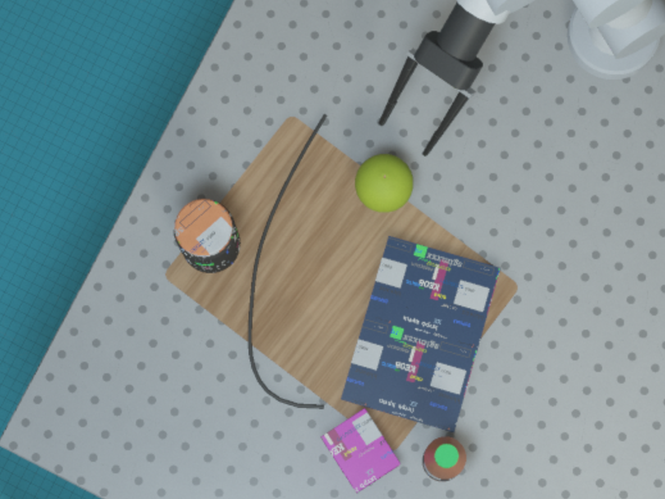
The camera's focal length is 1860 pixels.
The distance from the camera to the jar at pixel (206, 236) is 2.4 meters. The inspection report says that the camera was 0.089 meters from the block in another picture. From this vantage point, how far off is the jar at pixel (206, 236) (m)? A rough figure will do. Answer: 2.4 meters
